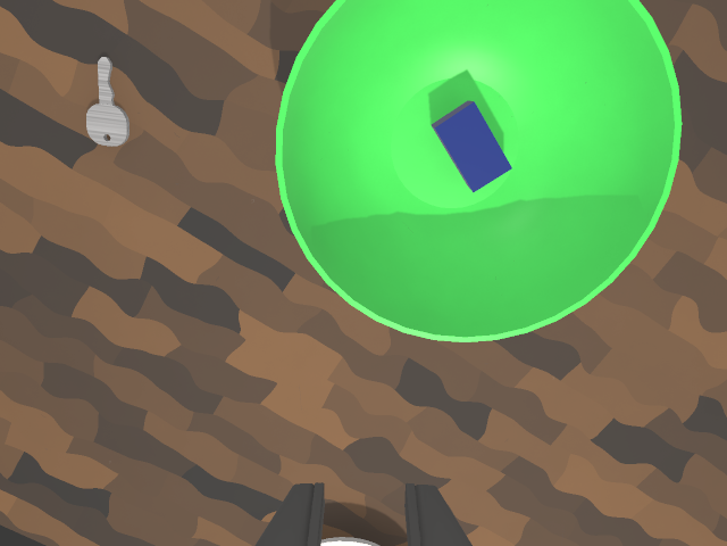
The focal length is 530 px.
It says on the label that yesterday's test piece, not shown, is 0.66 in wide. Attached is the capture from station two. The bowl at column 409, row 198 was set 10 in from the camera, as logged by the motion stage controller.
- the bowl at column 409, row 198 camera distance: 10 in
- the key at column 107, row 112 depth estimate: 9.7 in
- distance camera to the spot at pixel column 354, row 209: 9.5 in
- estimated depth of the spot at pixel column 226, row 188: 10.2 in
